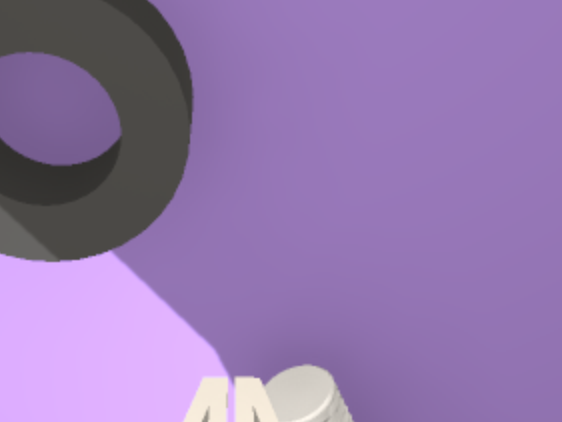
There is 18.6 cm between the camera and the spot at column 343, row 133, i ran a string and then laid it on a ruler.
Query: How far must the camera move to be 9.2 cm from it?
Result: That comes to 9.4 cm.
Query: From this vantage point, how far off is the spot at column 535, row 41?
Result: 17.9 cm from the camera.
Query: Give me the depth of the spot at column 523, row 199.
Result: 19.6 cm from the camera.
